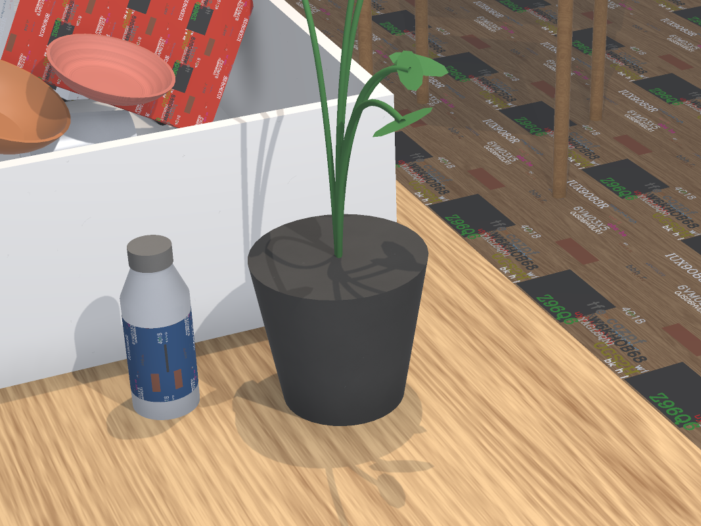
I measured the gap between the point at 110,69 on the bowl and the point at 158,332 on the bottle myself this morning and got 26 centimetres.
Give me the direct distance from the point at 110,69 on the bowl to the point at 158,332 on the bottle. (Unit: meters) 0.26
